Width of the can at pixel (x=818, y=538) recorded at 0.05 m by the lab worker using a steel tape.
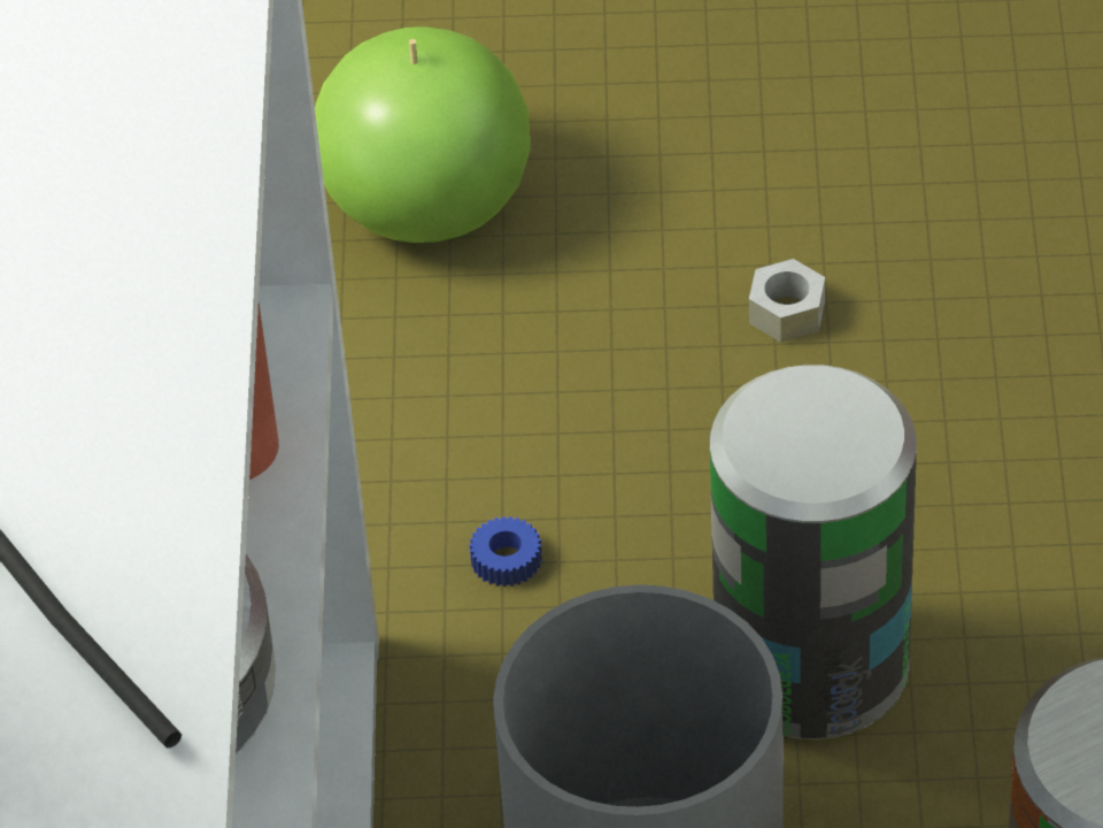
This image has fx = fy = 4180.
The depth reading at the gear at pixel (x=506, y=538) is 1.13 m.
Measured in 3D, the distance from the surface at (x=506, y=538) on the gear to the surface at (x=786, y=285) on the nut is 0.12 m.
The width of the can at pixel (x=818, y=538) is 0.05 m.
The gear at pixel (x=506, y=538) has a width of 0.02 m.
